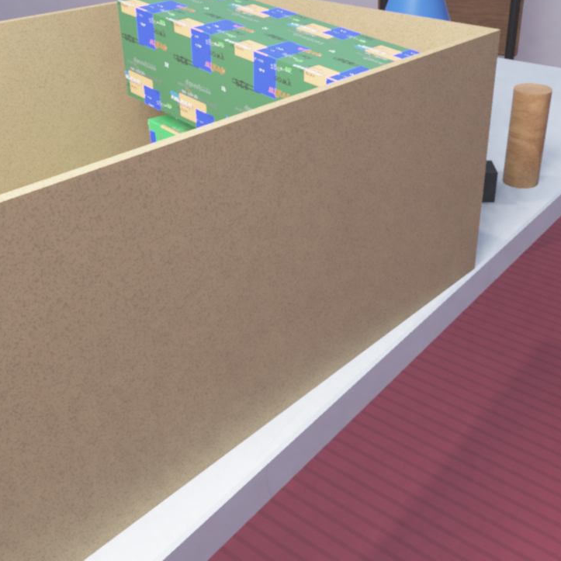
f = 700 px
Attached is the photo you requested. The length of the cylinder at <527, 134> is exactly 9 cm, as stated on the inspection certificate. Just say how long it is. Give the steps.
Real size = 9.0 cm (from the question)
There's nothing to calculate: the length is 9.0 cm.
